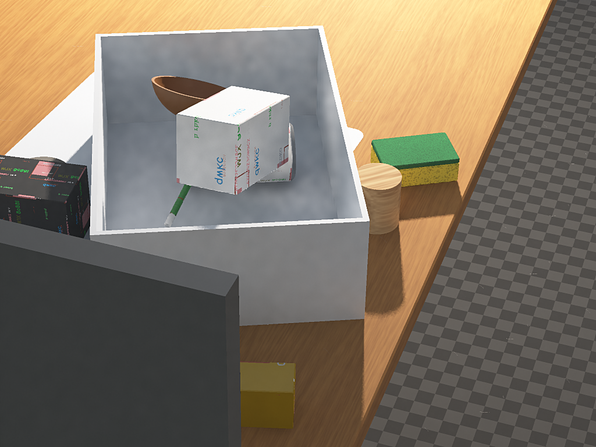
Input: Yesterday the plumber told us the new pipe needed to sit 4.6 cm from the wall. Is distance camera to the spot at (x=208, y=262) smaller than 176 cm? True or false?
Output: True
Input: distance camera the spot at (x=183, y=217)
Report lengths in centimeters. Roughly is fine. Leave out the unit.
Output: 151
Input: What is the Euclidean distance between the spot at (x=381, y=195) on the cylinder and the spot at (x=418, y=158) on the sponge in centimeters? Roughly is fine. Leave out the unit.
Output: 11
